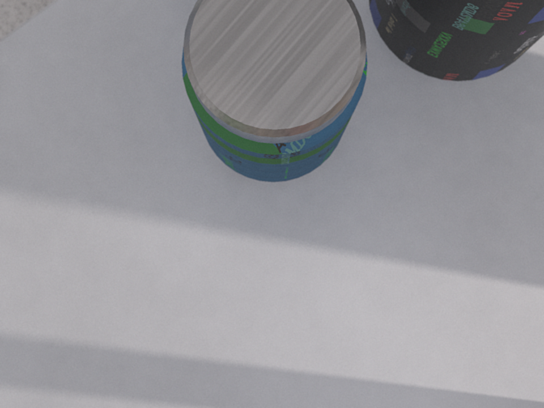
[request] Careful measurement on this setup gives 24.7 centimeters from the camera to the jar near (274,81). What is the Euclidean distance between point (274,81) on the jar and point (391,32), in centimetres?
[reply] 9.6 centimeters
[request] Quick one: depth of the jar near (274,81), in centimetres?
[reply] 24.7 centimeters
